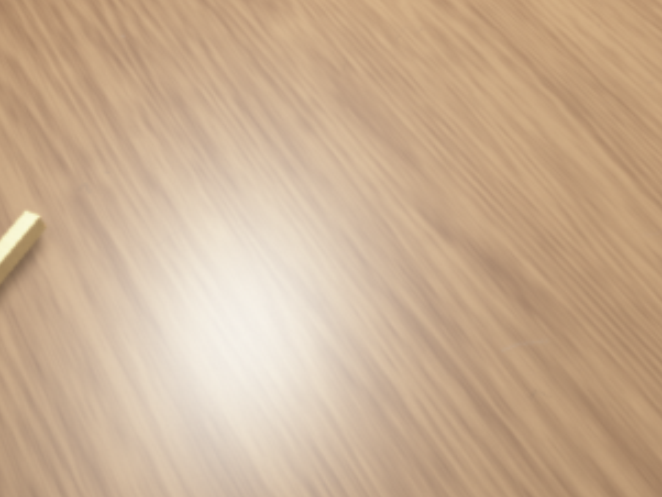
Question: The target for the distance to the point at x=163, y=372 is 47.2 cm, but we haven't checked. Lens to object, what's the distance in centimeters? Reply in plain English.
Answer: The distance from the camera to the point at x=163, y=372 is 19.6 cm.

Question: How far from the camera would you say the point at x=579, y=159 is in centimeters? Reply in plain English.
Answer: Along the camera's viewing axis, the point at x=579, y=159 is 27.6 cm out.

